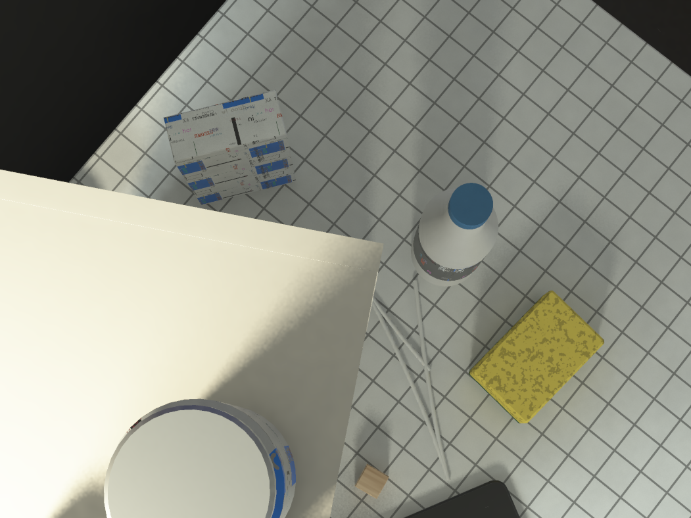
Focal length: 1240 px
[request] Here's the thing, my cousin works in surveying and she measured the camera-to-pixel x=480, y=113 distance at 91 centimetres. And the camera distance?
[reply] 91 centimetres.
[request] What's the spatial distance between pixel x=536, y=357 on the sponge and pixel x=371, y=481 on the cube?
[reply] I get 14.3 centimetres.
